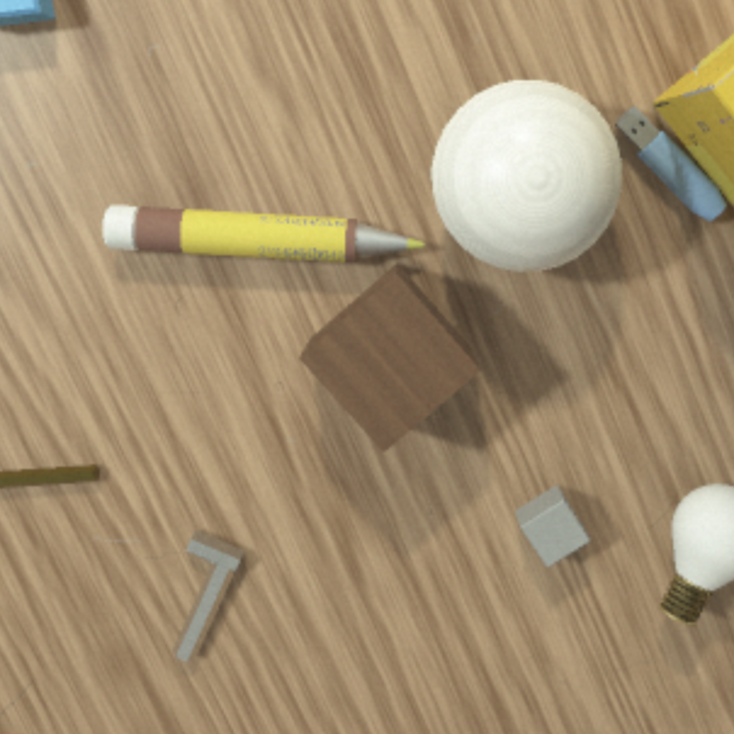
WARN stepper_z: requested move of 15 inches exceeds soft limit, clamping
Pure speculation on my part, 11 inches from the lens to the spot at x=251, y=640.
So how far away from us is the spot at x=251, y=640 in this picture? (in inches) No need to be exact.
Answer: 14 inches
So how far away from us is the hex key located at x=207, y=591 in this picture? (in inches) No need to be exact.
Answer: 14 inches
